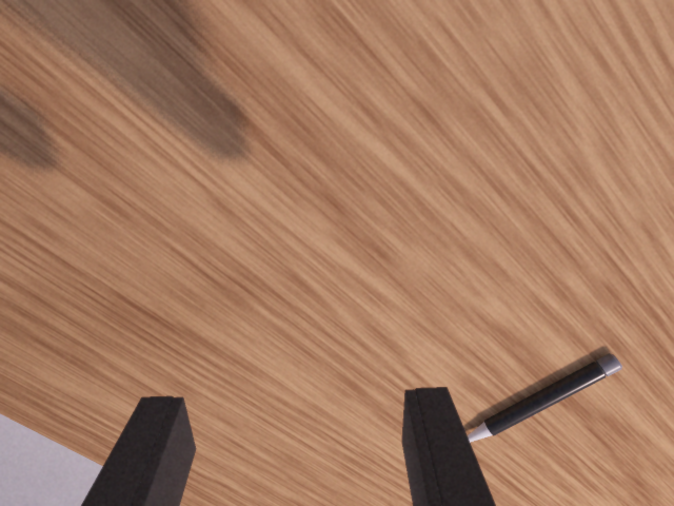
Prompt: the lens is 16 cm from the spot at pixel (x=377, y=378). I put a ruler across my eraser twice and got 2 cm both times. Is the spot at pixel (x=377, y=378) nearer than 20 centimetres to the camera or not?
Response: Yes

